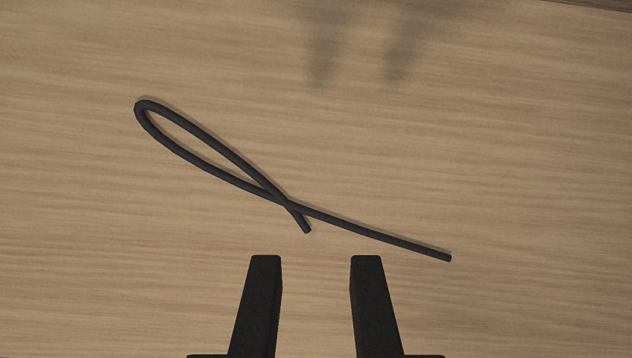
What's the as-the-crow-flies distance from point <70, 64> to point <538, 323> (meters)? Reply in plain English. In the real scene, point <70, 64> and point <538, 323> are separated by 0.425 m, point to point.
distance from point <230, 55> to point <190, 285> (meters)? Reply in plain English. A string stretched from point <230, 55> to point <190, 285> would measure 0.192 m.
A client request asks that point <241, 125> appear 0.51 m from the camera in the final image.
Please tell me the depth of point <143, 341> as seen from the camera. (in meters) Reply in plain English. The depth at point <143, 341> is 0.327 m.
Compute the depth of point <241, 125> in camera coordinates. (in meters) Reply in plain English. The distance from the camera to point <241, 125> is 0.236 m.
